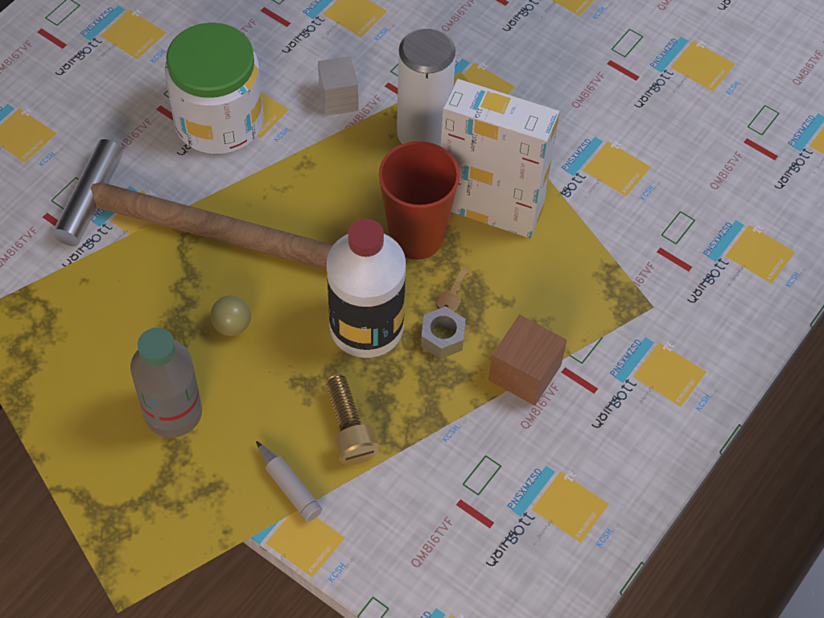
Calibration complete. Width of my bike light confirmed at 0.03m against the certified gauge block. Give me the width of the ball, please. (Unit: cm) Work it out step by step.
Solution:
Distance ~ 139.1 cm
Edges: (210, 315), (250, 315)
Apparent span = 250 - 210 = 40 px
Focal length ~ 1530 px
Actual span = distance * apparent span / focal length = 139.1 * 40 / 1530 = 3.6 cm
